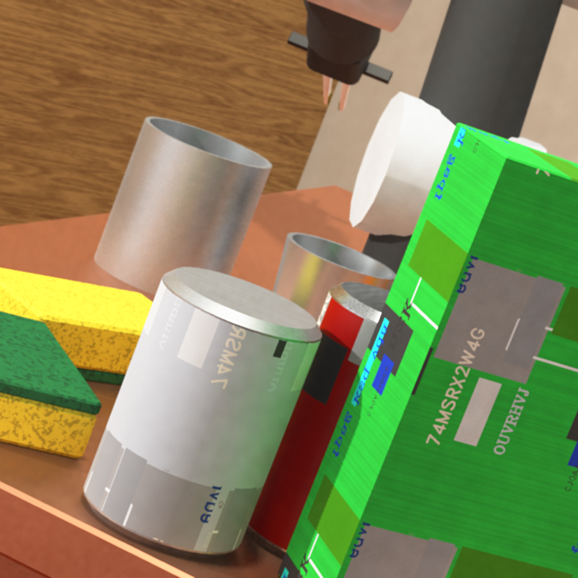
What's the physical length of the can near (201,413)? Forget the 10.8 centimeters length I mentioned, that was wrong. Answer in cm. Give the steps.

Depth ≈ 93.2 cm
Endpoints: (151, 546), (251, 283)
Span in the image = sqrt((251 - 151)^2 + (546 - 283)^2) = 281 px
Focal length ≈ 2140 px
True span = depth * span in the image / focal length = 93.2 * 281 / 2140 = 12.2 cm
